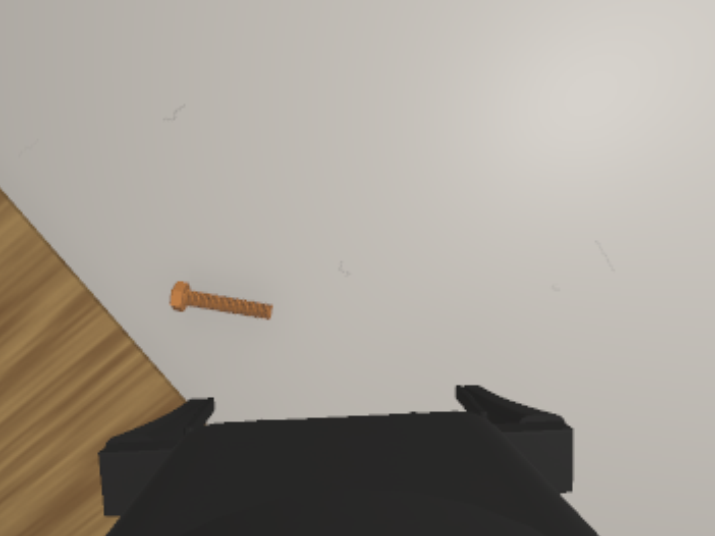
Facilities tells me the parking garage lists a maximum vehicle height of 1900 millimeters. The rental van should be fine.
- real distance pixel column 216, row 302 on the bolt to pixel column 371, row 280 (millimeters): 55
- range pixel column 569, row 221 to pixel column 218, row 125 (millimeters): 128
